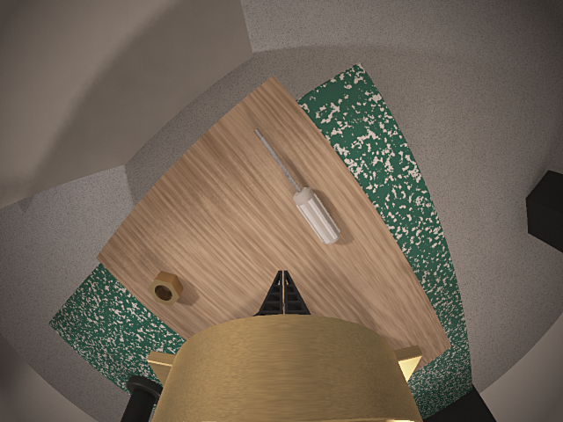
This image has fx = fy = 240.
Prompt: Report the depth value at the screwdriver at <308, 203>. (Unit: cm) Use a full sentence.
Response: The camera is separated from the screwdriver at <308, 203> by 24.3cm.

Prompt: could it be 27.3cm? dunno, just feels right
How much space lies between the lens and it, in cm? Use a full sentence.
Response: In camera coordinates, the screwdriver at <308, 203> has a depth of 24.3cm.

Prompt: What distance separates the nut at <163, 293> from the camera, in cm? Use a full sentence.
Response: The nut at <163, 293> sits 28.8cm from the camera.

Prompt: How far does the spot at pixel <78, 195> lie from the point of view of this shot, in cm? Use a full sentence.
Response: Seen from the camera, the spot at pixel <78, 195> lies at a depth of 102.7cm.

